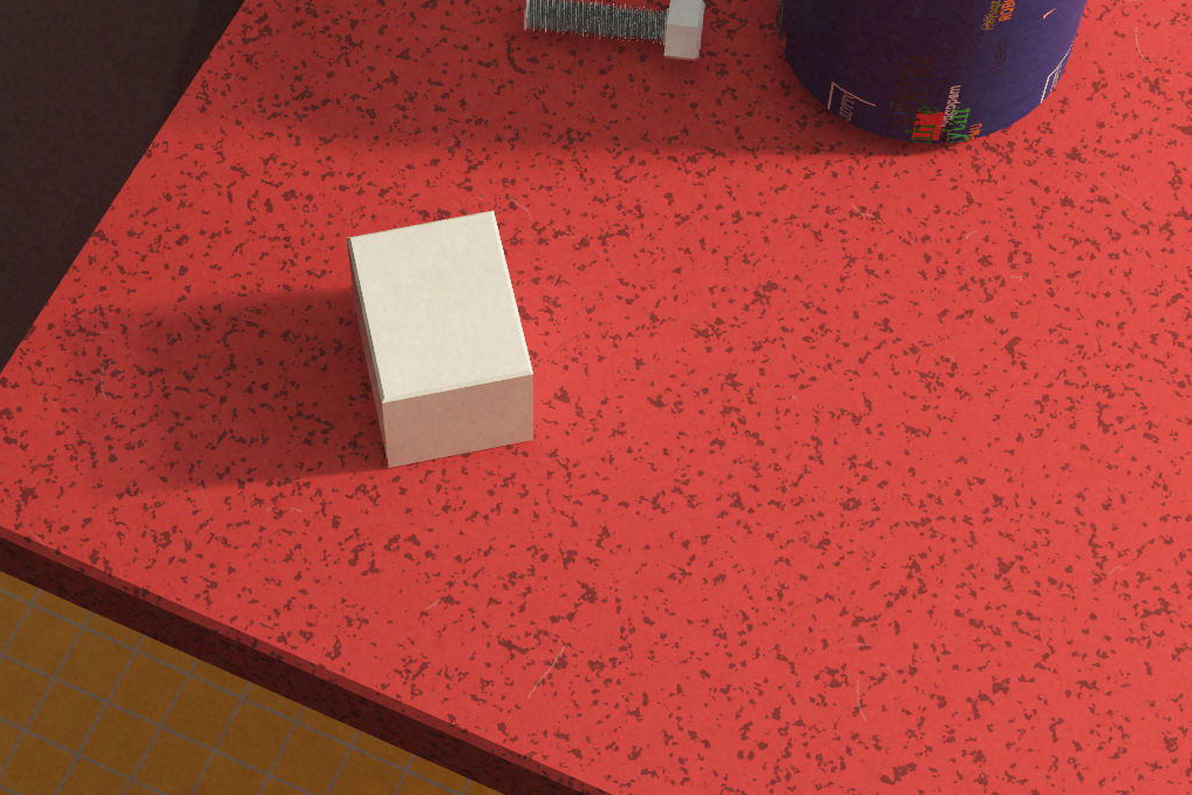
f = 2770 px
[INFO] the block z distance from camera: 65 cm
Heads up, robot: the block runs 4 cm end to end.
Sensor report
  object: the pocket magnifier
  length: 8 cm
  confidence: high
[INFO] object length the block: 4 cm
